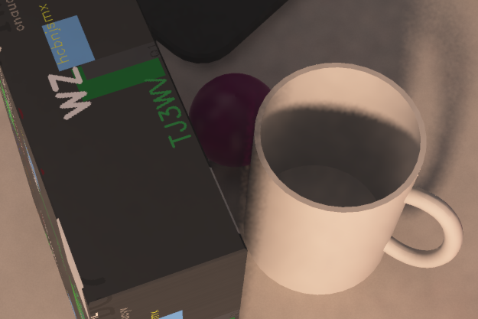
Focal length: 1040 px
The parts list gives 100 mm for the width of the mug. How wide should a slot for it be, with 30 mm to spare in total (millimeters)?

130 mm.

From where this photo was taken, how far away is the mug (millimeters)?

629 mm.

